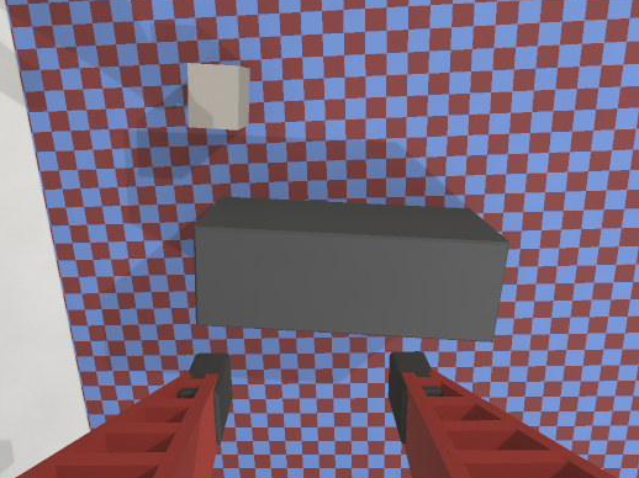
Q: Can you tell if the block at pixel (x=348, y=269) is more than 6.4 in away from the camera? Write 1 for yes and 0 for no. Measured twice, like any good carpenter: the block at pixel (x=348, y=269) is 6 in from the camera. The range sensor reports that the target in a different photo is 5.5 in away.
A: 0
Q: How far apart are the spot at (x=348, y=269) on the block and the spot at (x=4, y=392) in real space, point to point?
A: 7.2 in
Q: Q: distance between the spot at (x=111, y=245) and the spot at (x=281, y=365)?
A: 3.5 in
